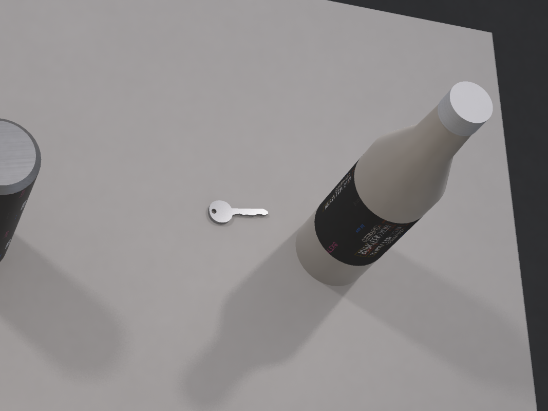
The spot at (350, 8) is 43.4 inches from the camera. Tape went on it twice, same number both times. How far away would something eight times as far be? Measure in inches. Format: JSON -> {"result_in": 347.2}
